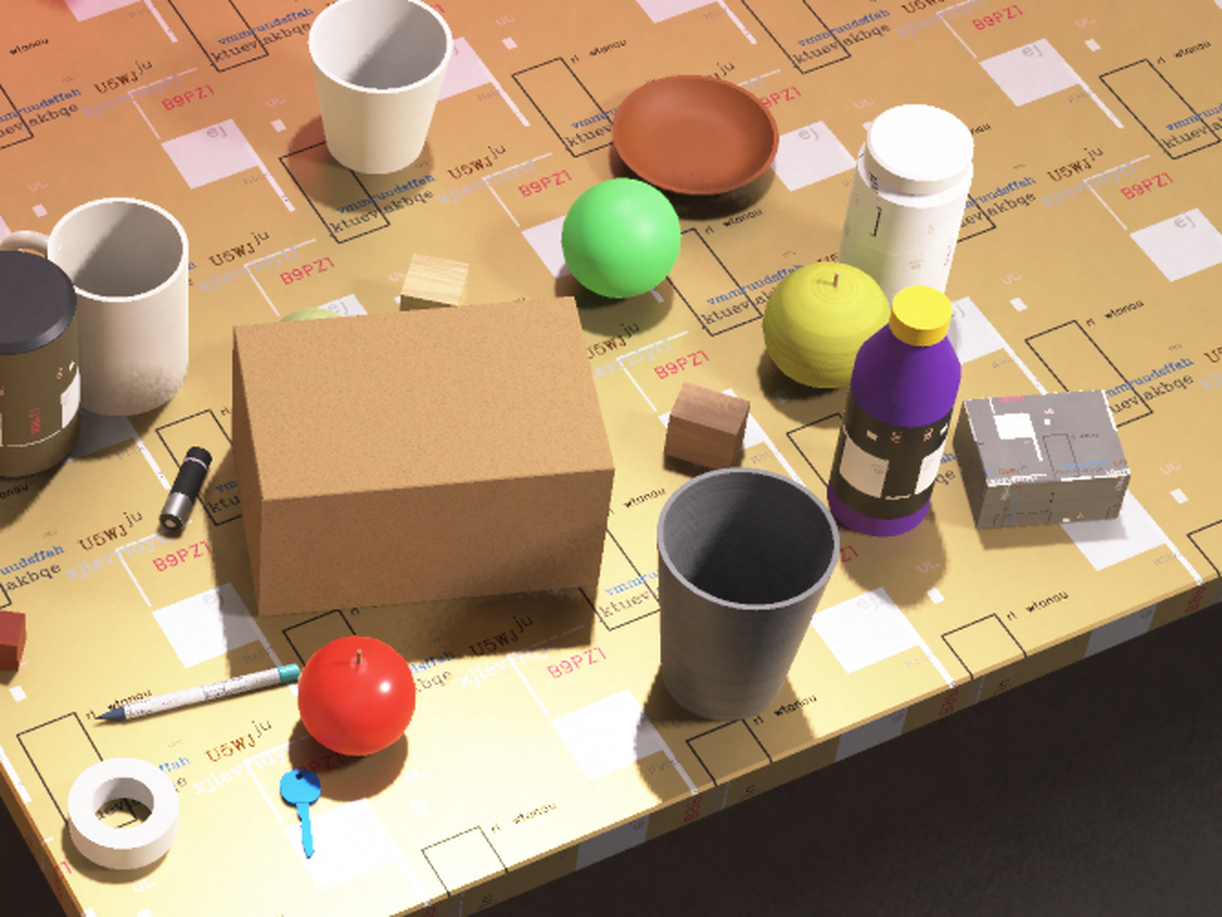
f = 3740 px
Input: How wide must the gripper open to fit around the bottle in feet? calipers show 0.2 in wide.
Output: Roughly 0.2 ft. The 0.2 in figure must have the wrong number or unit.
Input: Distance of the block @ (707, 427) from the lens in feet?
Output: 6.6 ft
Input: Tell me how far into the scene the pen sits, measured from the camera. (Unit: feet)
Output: 6.4 ft
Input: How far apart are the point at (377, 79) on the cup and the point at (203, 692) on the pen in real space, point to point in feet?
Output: 1.5 ft
